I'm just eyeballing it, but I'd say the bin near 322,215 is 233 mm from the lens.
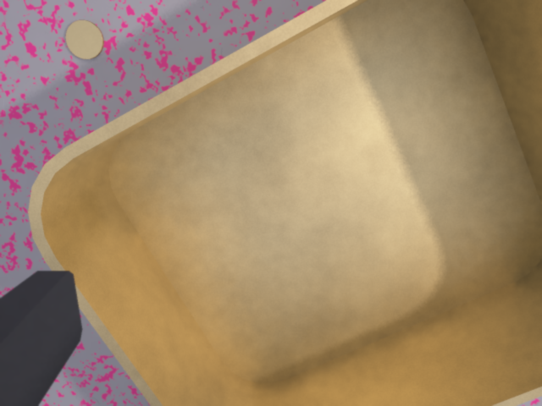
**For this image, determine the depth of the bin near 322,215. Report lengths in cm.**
28.2

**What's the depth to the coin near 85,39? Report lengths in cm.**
25.4

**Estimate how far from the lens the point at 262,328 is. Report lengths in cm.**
30.7

